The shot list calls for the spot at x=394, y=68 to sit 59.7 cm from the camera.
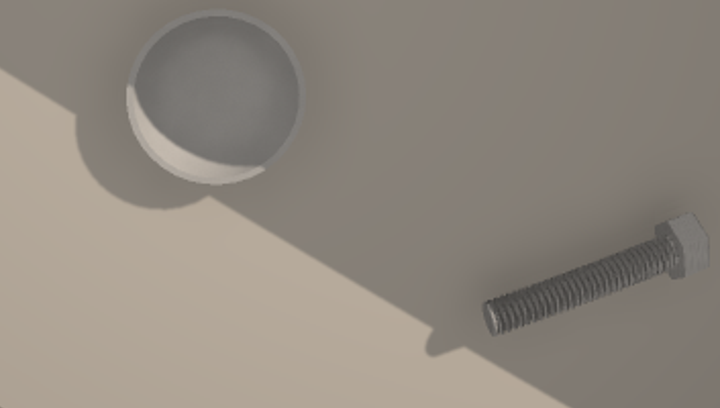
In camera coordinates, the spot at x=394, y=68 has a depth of 39.2 cm.
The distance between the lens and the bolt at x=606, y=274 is 43 cm.
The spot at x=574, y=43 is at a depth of 40.7 cm.
